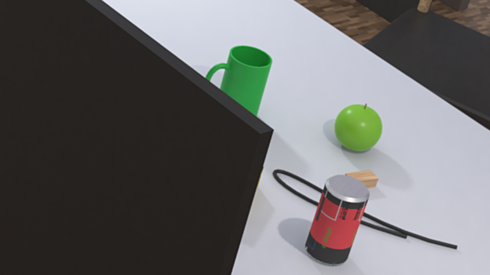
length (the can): 0.13 m.
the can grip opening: 0.07 m.
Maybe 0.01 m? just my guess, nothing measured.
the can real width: 0.07 m.
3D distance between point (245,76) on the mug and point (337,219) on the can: 0.38 m.
